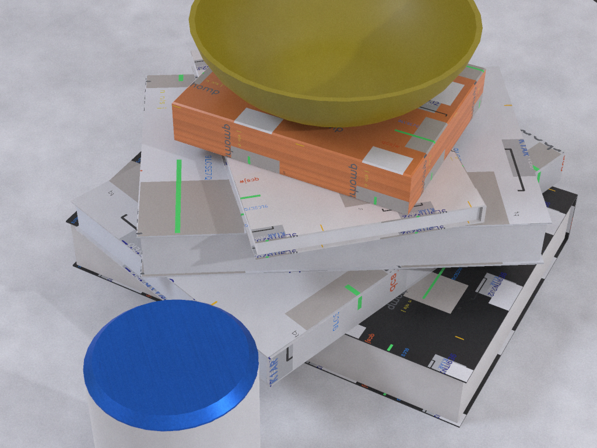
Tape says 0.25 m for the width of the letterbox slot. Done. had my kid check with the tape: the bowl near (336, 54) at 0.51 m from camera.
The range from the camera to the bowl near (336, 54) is 0.51 m.
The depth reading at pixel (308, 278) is 0.485 m.
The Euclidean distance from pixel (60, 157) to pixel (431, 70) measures 0.219 m.
